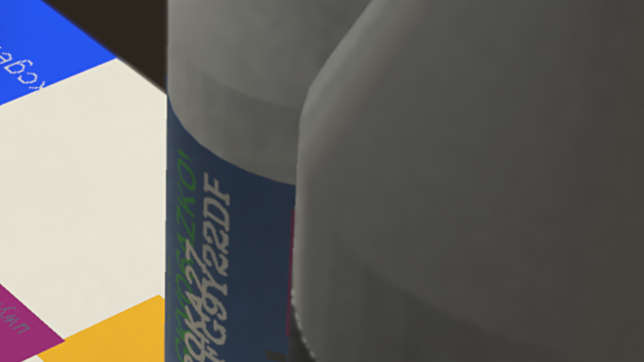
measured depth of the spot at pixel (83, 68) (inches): 19
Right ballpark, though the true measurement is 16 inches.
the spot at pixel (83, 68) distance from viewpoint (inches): 16
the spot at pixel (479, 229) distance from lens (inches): 8
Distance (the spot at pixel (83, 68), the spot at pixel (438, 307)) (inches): 9
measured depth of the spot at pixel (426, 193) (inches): 8
